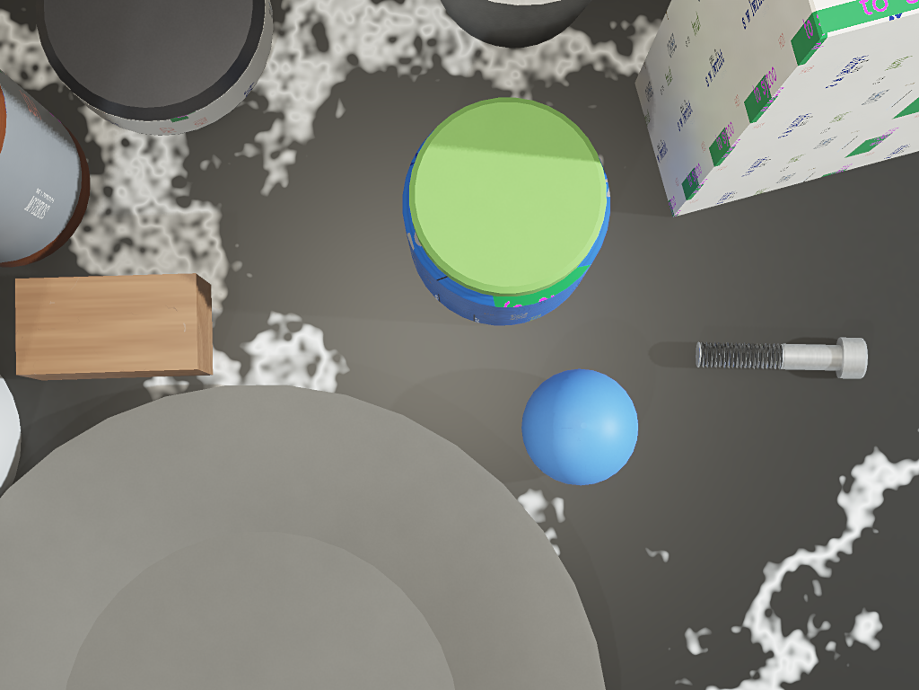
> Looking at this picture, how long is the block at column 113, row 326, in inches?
approx. 2.8 in
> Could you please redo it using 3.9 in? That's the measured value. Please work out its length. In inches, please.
3.9 in
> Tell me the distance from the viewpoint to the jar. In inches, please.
approx. 29.9 in
